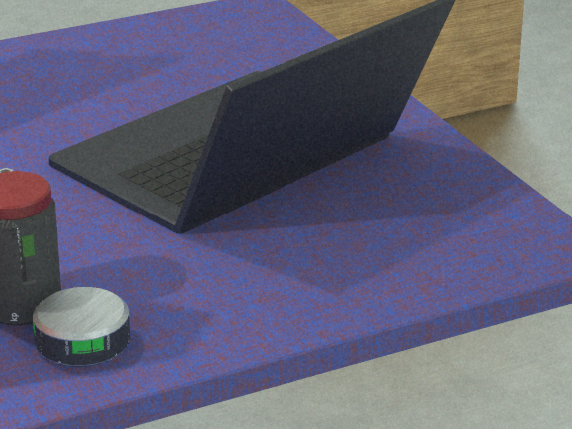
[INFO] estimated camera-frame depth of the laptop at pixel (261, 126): 1.64 metres
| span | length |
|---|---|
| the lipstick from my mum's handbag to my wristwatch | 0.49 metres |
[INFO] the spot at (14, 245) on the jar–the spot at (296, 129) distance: 0.34 metres
